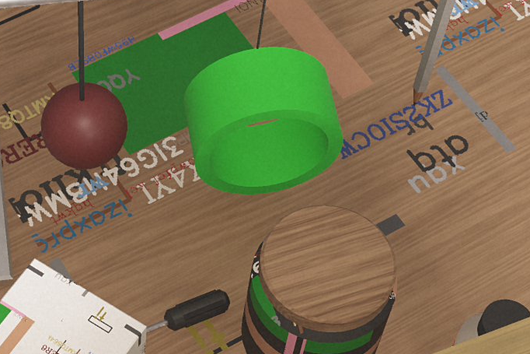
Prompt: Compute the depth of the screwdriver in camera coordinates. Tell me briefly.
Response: Close to 91.9 centimeters.

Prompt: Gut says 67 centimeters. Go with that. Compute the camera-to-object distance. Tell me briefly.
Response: 91.9 centimeters.

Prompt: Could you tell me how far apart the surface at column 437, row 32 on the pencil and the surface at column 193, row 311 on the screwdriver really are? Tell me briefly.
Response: 23.2 centimeters

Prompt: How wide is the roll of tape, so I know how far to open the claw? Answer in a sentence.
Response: It's about 9.2 centimeters across.

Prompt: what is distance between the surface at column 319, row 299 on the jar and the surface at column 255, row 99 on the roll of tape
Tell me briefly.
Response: Around 12.9 centimeters.

